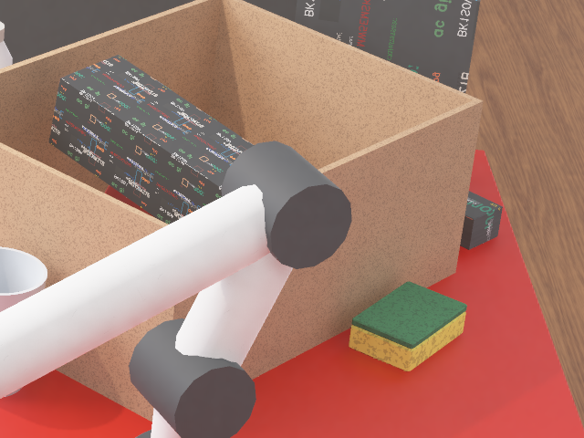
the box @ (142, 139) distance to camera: 2.14 m
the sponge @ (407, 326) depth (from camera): 2.18 m
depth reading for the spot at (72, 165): 2.32 m
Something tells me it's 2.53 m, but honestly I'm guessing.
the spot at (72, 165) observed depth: 2.32 m
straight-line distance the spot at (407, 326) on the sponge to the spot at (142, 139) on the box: 0.27 m
